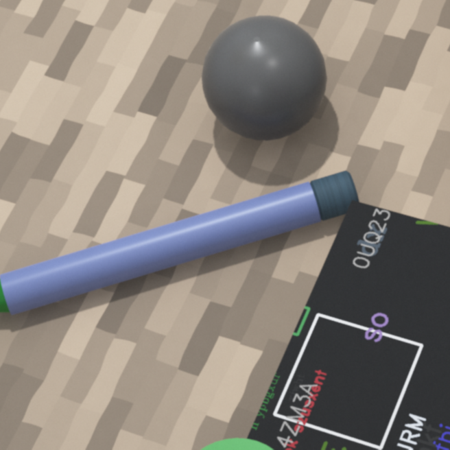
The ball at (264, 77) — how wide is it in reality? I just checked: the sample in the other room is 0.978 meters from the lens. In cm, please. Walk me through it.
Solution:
Distance from the camera ≈ 68.4 cm
Endpoints: (202, 87), (325, 68)
Span in the image = √((325 - 202)² + (87 - 68)²) = 124 px
Focal length ≈ 1910 px
True span = distance from the camera · span in the image / focal length = 68.4 · 124 / 1910 = 4.4 cm
